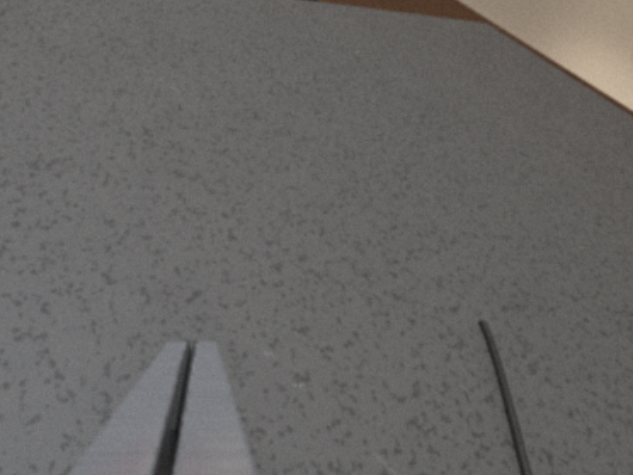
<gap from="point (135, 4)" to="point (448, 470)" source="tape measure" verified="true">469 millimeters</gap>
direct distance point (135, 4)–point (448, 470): 469 millimeters
